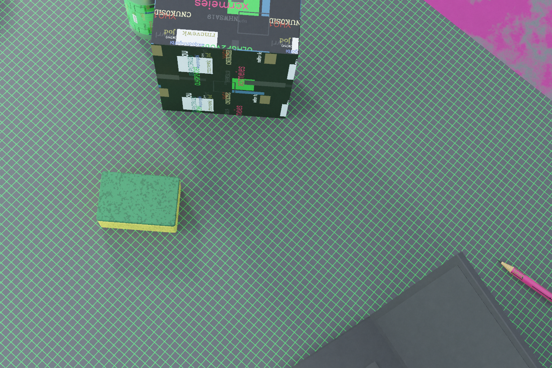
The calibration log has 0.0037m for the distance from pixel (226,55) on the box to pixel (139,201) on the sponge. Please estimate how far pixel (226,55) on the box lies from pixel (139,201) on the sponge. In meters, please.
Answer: It looks closer to 0.22m, so I'd double-check that 0.0037m.
